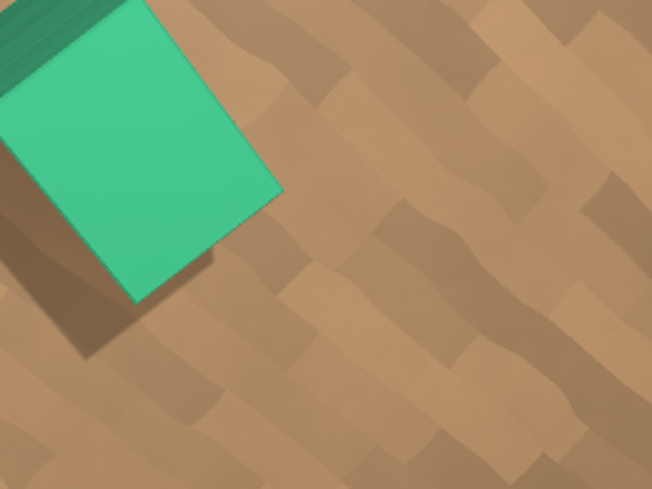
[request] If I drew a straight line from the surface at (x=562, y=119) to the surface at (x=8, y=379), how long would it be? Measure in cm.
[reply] 21.6 cm
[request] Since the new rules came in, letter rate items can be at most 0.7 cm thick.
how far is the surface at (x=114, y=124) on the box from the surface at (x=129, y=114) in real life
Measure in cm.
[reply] 0.5 cm
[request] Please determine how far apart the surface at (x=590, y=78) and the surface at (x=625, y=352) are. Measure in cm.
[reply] 11 cm
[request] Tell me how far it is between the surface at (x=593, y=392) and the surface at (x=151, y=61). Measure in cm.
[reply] 26.5 cm
